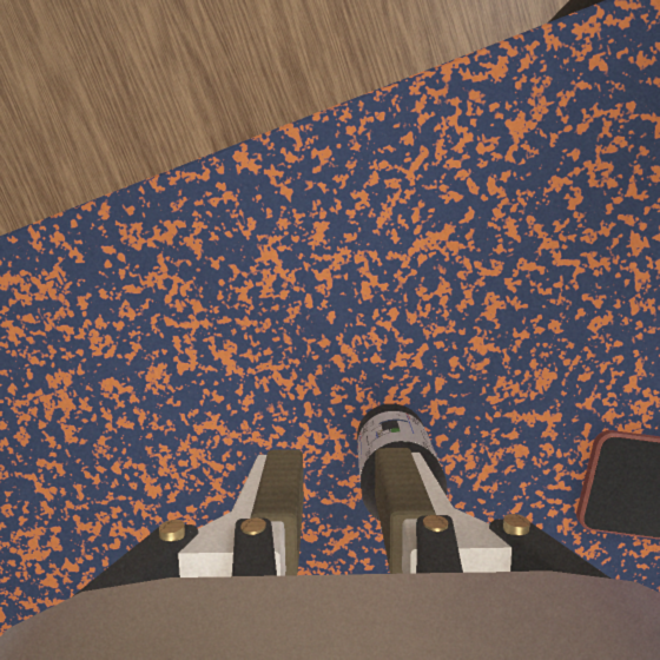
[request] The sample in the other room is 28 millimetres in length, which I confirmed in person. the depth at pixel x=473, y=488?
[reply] 341 millimetres.
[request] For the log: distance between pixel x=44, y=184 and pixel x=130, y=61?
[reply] 297 millimetres.
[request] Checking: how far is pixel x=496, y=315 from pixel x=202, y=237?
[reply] 194 millimetres.
